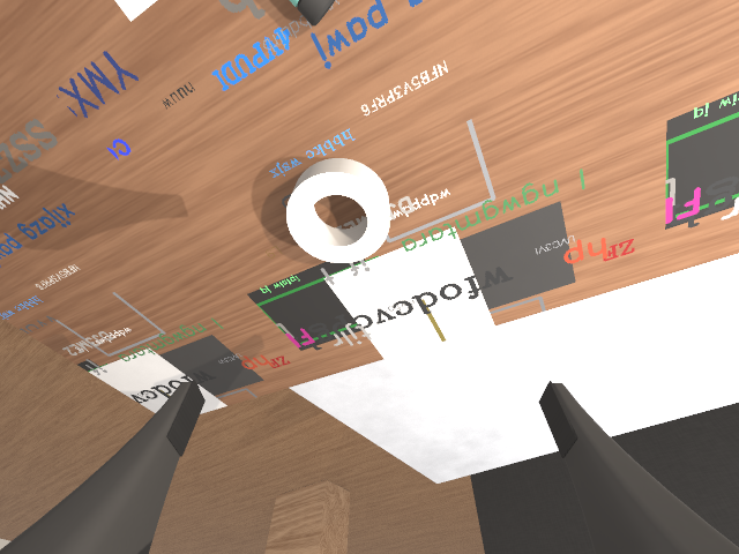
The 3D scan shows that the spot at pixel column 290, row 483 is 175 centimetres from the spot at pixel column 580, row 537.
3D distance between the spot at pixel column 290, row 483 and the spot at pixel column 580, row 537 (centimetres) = 175
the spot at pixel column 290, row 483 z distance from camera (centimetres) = 181.7
